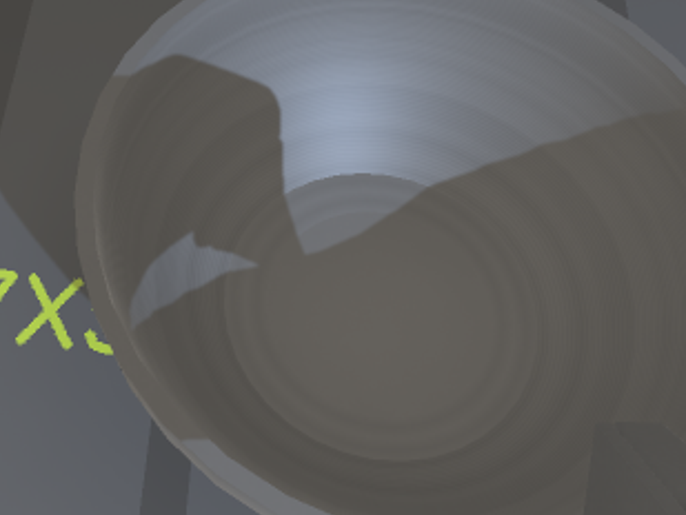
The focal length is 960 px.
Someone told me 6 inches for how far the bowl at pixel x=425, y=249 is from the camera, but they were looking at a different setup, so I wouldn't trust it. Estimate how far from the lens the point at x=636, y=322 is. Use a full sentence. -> The depth of the point at x=636, y=322 is 8 inches.
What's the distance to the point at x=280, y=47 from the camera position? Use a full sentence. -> Relative to the camera, the point at x=280, y=47 sits at a depth of 8 inches.
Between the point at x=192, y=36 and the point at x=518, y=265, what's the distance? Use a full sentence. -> A straight line from the point at x=192, y=36 to the point at x=518, y=265 would be 3 inches long.
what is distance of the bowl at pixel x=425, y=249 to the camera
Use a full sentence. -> Seen from the camera, the bowl at pixel x=425, y=249 lies at a depth of 8 inches.
